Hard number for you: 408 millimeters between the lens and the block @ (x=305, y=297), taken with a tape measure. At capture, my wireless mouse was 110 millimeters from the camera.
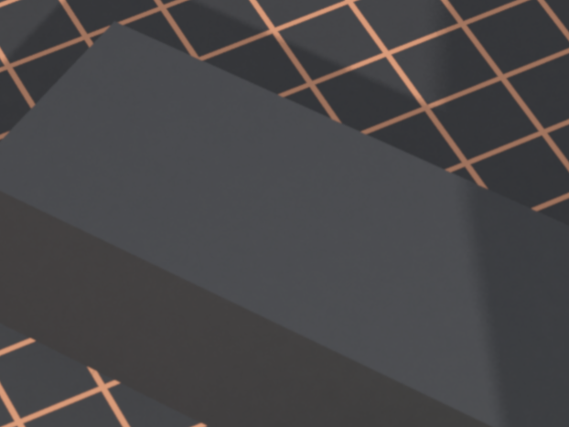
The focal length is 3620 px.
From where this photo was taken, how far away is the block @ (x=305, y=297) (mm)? 408
